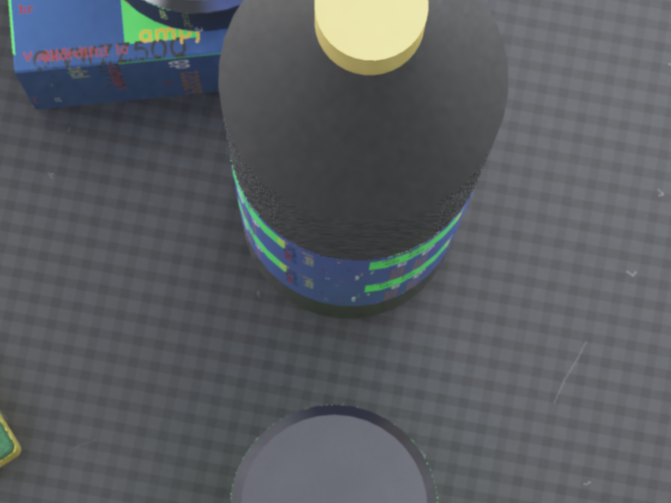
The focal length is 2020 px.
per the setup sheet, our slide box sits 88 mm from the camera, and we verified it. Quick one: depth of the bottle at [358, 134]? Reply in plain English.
Around 573 mm.

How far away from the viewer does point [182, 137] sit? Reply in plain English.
It's 846 mm away.

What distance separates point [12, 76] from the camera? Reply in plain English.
Point [12, 76] sits about 849 mm away.

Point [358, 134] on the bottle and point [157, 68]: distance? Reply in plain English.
242 mm or so.

